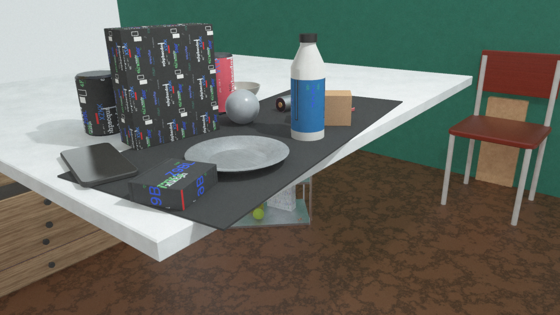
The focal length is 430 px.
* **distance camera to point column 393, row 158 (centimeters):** 322
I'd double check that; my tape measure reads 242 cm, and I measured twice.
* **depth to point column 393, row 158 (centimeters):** 242
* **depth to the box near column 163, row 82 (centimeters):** 52
